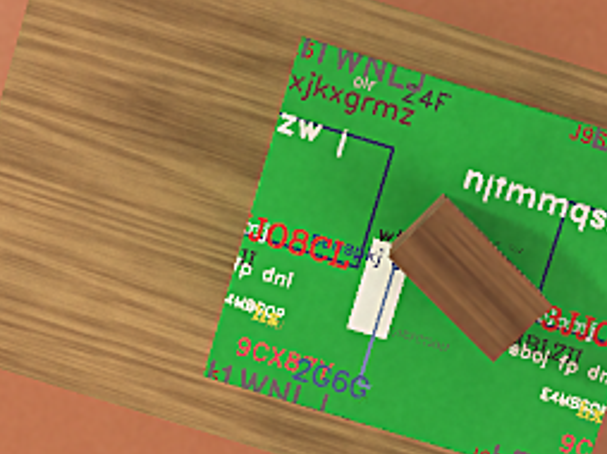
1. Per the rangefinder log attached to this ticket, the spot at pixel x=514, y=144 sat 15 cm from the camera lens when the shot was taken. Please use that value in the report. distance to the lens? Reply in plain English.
The depth of the spot at pixel x=514, y=144 is 15 cm.
